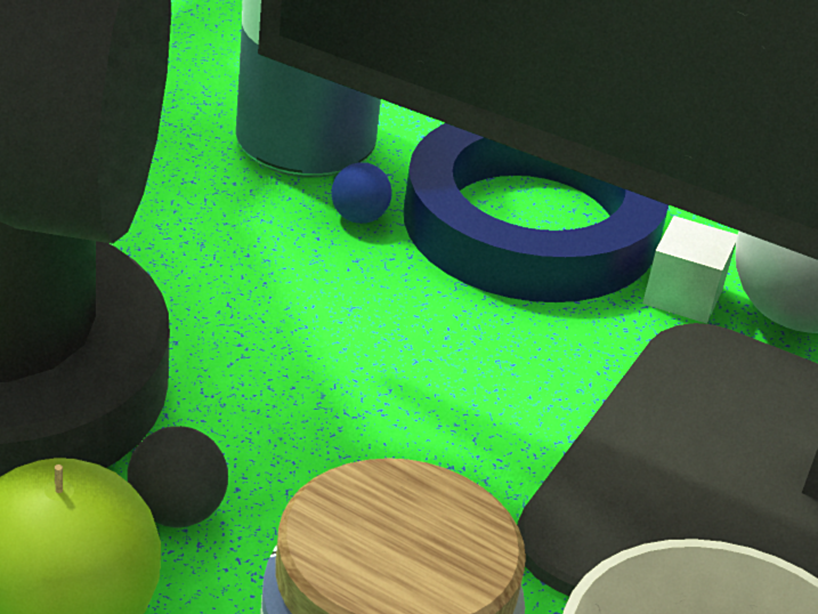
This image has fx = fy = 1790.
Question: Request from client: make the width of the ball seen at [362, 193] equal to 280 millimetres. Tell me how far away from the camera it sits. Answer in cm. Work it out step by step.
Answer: Physical size ≈ 2.6 cm
Edges: (340, 213), (383, 171)
Size in the image = √((383 - 340)² + (213 - 171)²) = 60 px
Depth = focal length · physical size / size in the image = 1790 · 2.6 / 60 = 77.6 cm
